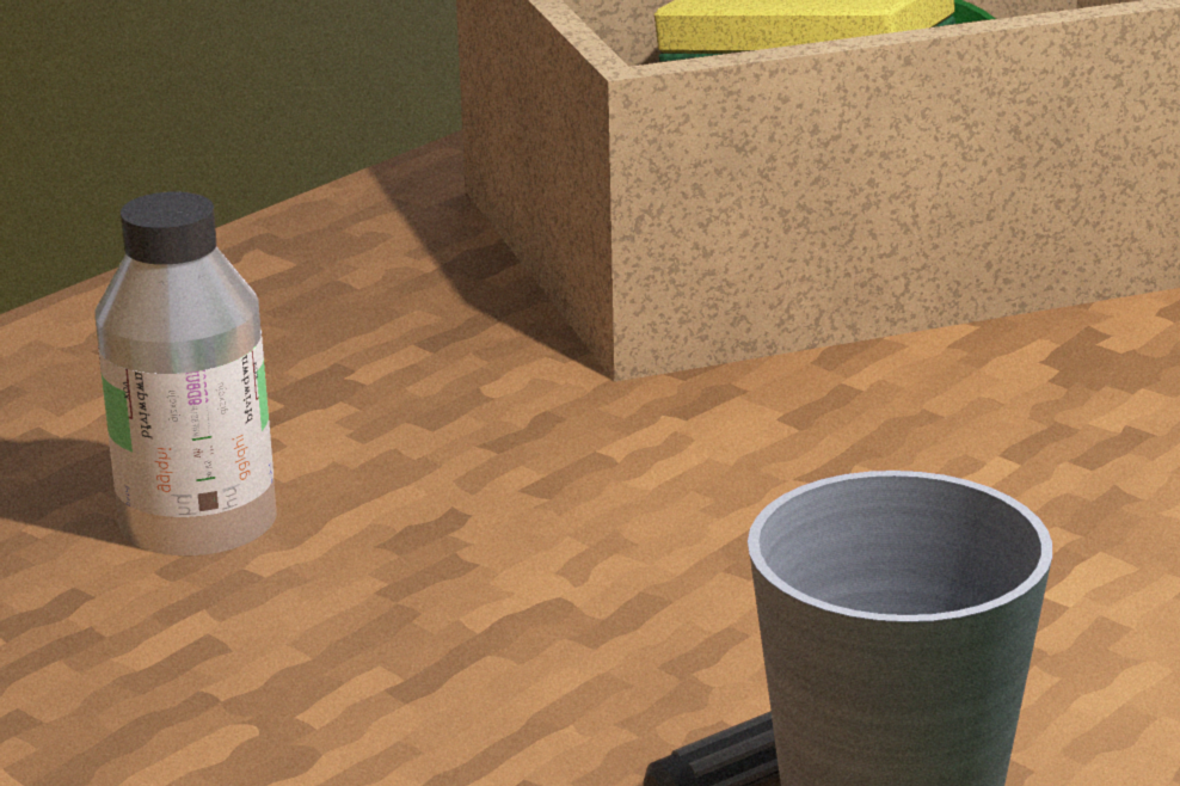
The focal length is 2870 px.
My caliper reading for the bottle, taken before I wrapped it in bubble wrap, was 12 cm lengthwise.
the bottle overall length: 12 cm.
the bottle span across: 5.2 cm.
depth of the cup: 74 cm.
